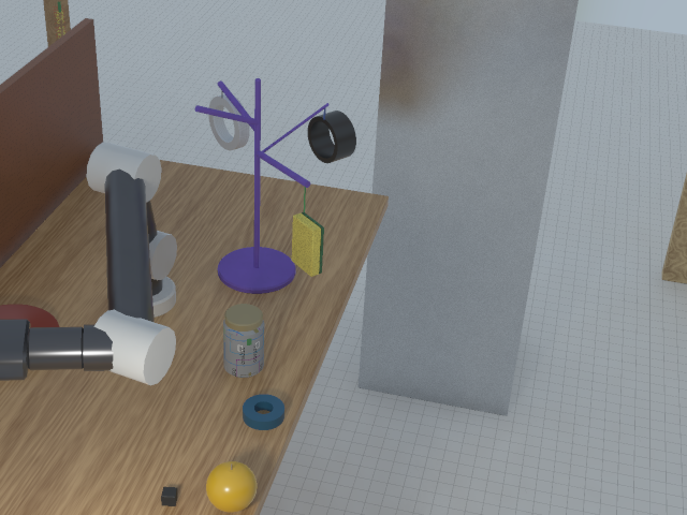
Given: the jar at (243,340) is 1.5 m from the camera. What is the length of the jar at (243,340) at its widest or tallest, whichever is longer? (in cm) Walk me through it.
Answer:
Distance from the camera = 150.0 cm (your figure)
Edge pixels: (243, 304), (243, 377)
Apparent span = 377 - 304 = 73 px
Focal length ~ 1080 px
Physical span = distance from the camera * apparent span / focal length = 150.0 * 73 / 1080 = 10.1 cm
